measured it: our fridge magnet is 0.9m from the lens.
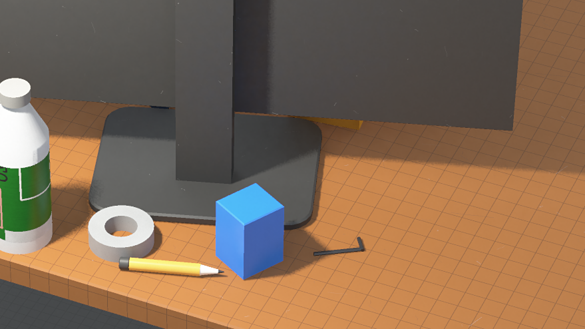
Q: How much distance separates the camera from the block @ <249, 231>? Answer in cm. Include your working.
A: True span ≈ 6.4 cm
Edges: (215, 231), (283, 231)
Span in the image = 283 − 215 = 68 px
Focal length ≈ 3060 px
Depth = focal length × true span ÷ span in the image = 3060 × 6.4 ÷ 68 = 288.0 cm
